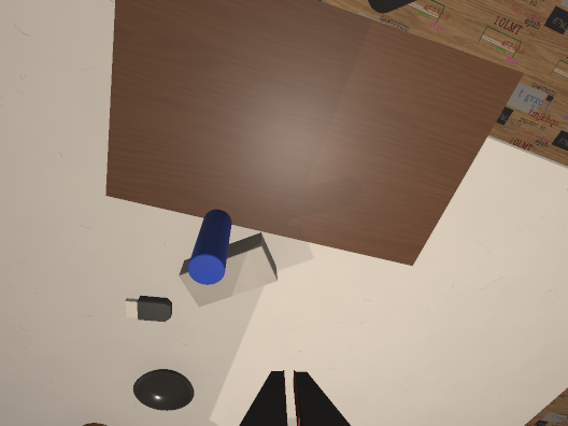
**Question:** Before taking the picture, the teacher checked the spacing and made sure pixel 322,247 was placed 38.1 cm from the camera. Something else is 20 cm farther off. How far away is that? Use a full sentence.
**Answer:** That would be 58.1 cm.

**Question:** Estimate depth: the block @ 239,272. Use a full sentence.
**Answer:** Seen from the camera, the block @ 239,272 lies at a depth of 34.6 cm.

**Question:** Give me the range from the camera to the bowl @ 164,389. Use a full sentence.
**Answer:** In camera coordinates, the bowl @ 164,389 has a depth of 45.5 cm.

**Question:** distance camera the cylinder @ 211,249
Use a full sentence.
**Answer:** In camera coordinates, the cylinder @ 211,249 has a depth of 26.9 cm.

